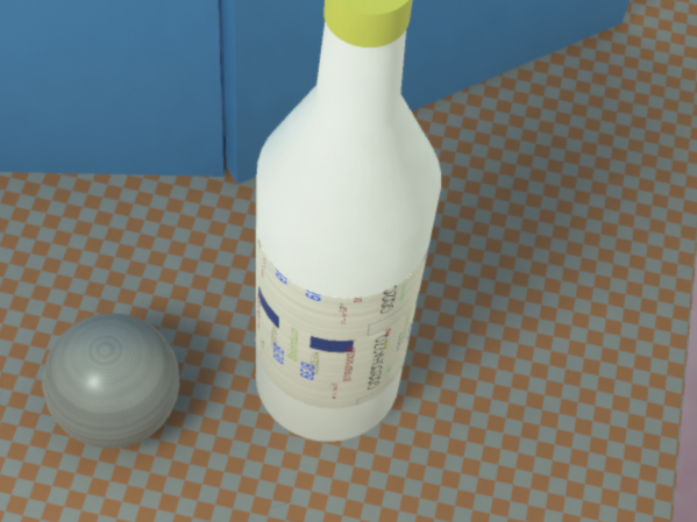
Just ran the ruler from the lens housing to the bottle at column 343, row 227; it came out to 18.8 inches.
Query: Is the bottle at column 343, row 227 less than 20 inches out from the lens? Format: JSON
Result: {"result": true}
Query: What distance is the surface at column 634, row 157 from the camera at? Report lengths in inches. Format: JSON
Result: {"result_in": 28.5}
